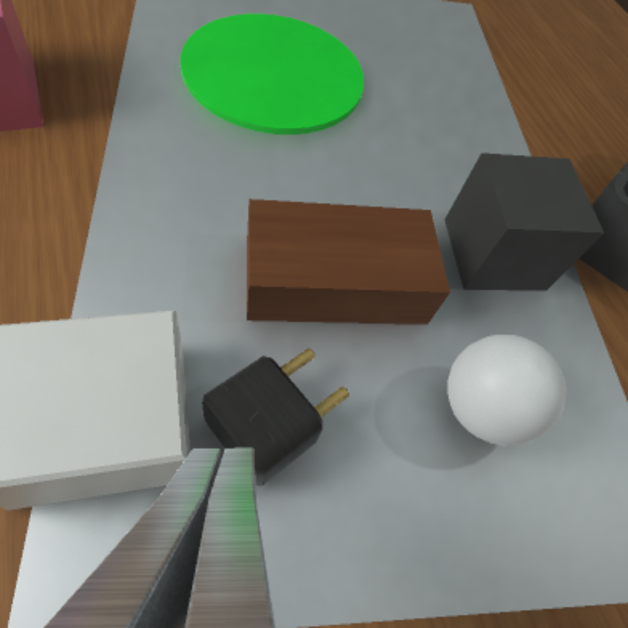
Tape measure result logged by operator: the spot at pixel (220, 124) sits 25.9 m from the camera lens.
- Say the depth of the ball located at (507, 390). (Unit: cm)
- 16.1 cm
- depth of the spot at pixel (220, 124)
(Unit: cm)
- About 25.9 cm, going by the photo. Is 25.9 m a typo?
